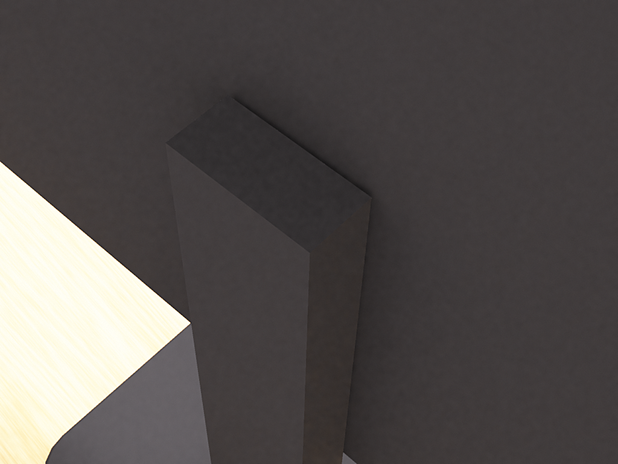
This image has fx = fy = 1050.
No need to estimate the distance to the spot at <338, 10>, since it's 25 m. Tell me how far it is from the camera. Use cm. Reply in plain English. I think there's been a mix-up: it looks like 24.6 centimetres, not 25 m.
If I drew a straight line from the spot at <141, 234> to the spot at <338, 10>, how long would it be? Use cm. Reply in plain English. The distance is about 21.1 centimetres.
